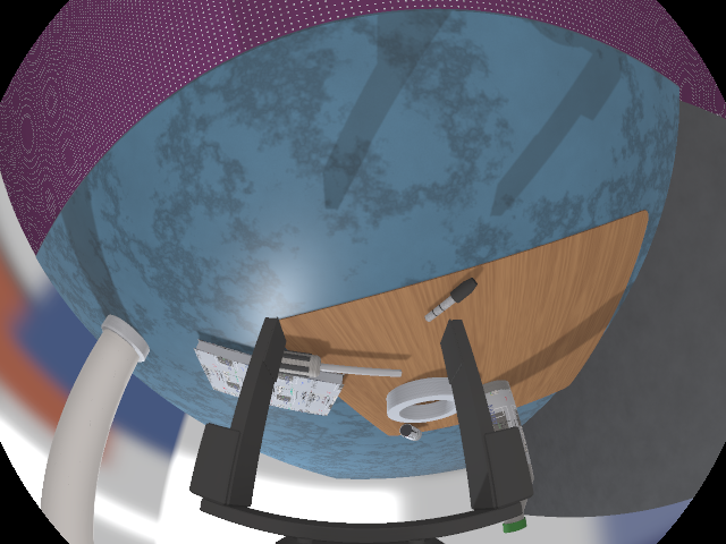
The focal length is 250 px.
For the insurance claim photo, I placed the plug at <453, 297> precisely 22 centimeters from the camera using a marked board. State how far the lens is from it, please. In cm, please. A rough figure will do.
That's given as 22 centimeters.
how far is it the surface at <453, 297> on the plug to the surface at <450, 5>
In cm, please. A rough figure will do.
Straight line: 138 centimeters.
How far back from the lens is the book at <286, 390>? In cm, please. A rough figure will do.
34 centimeters from the camera.
